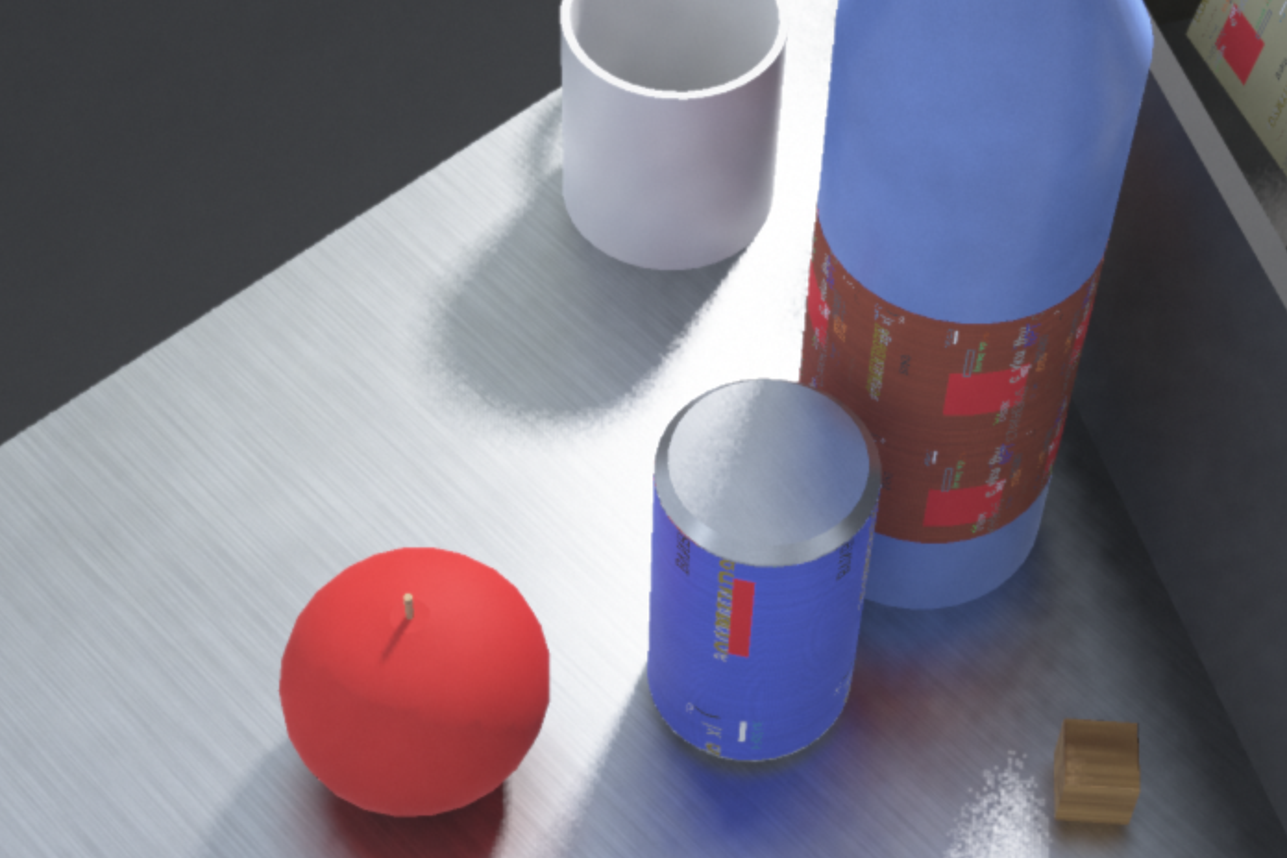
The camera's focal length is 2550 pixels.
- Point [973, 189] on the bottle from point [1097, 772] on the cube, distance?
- 21.1 cm.
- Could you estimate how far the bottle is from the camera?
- 68.8 cm.
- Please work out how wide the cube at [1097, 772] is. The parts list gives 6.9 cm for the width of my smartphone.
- 2.6 cm.
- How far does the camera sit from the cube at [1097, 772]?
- 79.1 cm.
